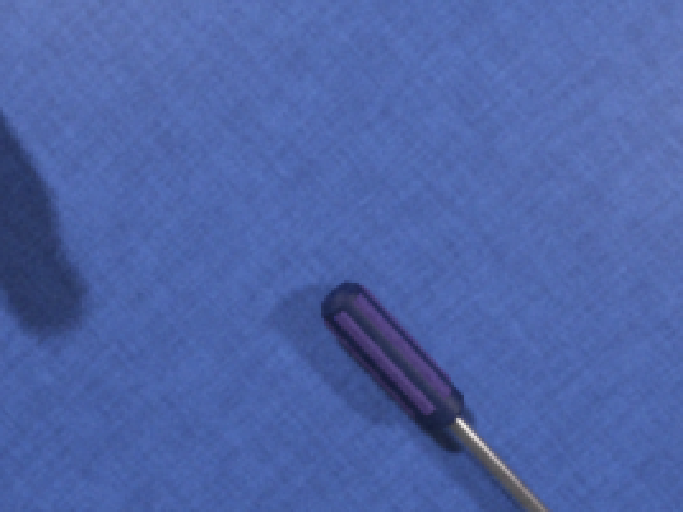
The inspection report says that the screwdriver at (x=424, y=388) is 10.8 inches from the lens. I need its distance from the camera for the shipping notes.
10.8 inches
